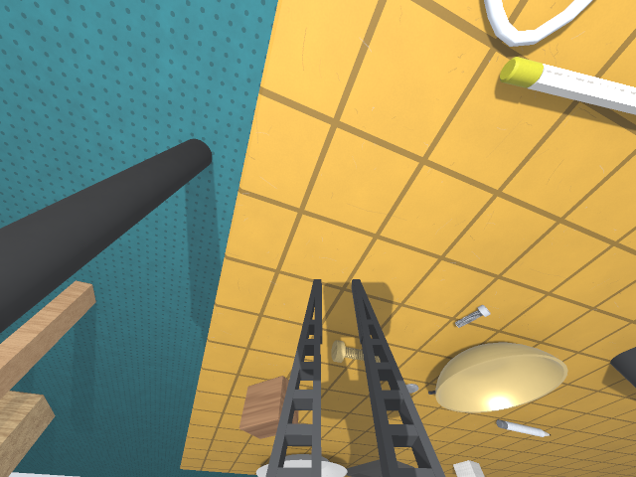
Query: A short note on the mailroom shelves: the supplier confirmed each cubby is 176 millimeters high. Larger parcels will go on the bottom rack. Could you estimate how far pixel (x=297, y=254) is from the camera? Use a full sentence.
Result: The range from the camera to pixel (x=297, y=254) is 174 millimeters.
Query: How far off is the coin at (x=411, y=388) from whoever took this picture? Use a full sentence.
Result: Seen from the camera, the coin at (x=411, y=388) lies at a depth of 290 millimeters.
